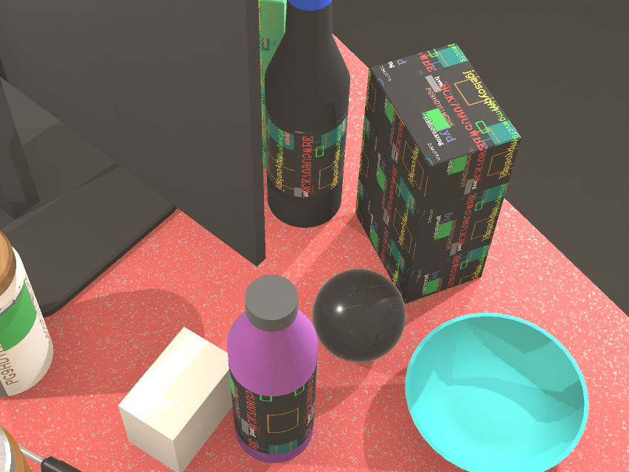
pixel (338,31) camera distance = 222.9 centimetres.
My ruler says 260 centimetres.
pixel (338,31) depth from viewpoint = 260 centimetres.
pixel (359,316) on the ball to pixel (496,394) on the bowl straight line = 13.9 centimetres.
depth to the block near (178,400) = 77.2 centimetres.
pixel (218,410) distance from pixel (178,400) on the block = 5.1 centimetres.
